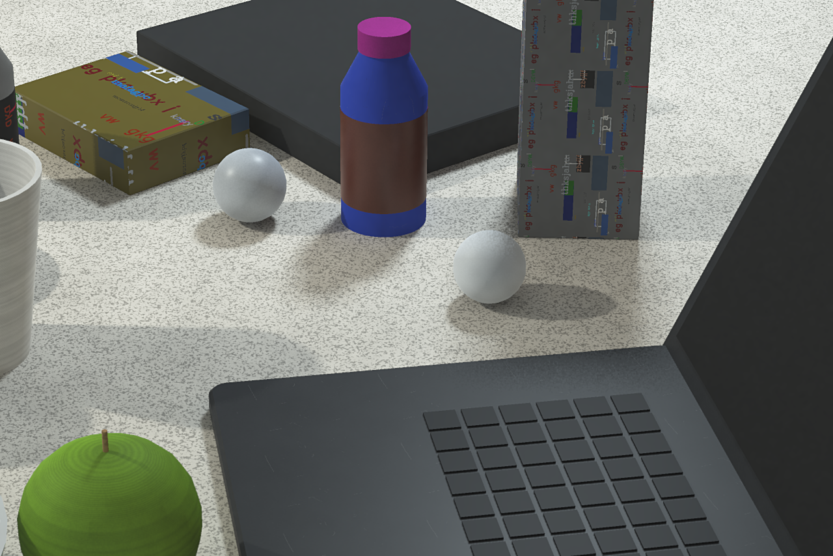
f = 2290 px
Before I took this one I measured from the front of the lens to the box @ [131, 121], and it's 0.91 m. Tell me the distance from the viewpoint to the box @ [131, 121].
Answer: 0.91 m
